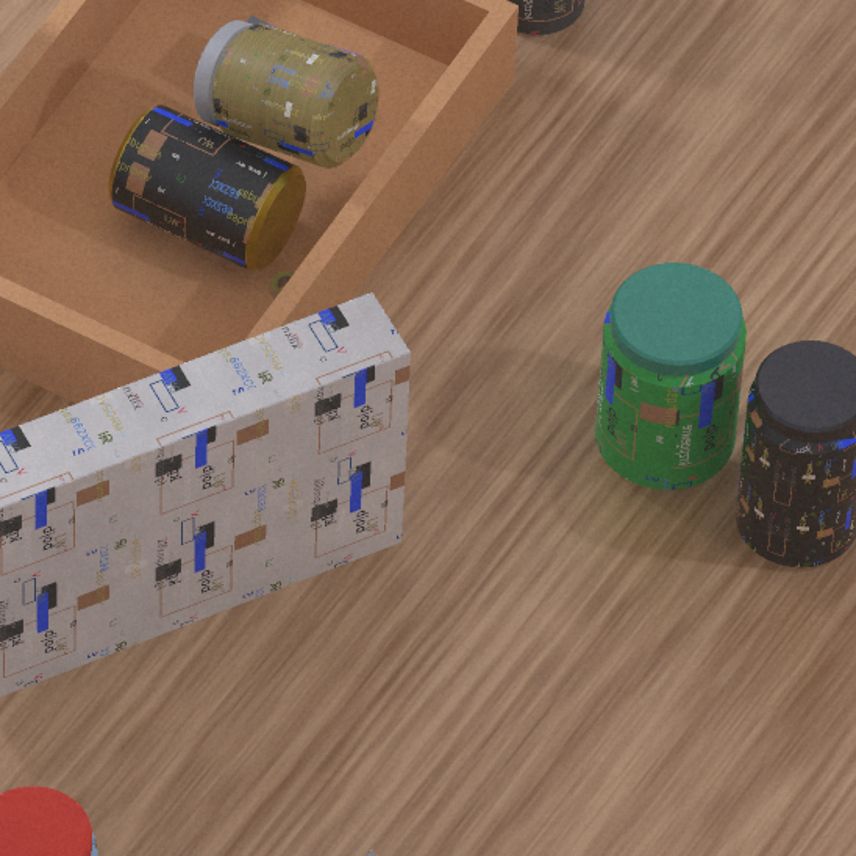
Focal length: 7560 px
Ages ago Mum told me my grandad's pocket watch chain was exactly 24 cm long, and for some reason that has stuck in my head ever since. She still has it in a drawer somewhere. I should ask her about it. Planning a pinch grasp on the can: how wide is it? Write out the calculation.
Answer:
Depth ≈ 488.6 cm
Opposite edges: (183, 239), (230, 136)
Size in the image = √((230 − 183)² + (239 − 136)²) = 113 px
Actual size = depth × size in the image / focal length = 488.6 × 113 / 7560 = 7.3 cm
